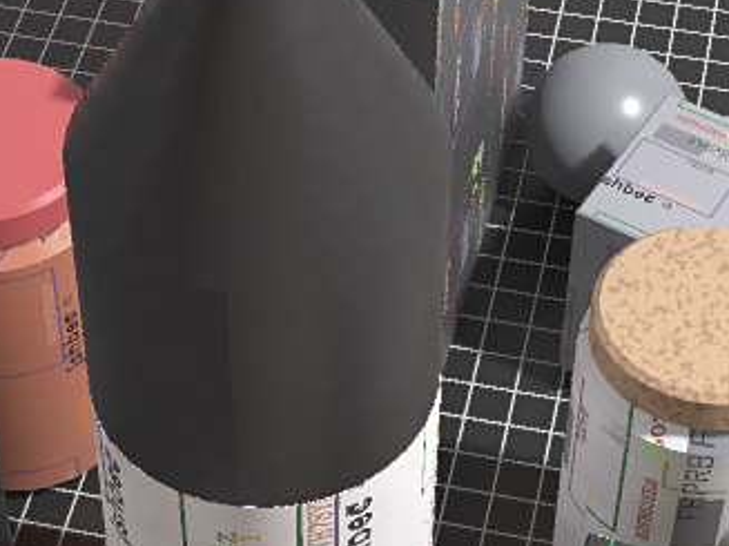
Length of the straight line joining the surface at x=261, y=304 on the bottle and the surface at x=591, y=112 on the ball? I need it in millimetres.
315
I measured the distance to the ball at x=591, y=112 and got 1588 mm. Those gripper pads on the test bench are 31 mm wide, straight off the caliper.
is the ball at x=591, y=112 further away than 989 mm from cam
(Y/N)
Y
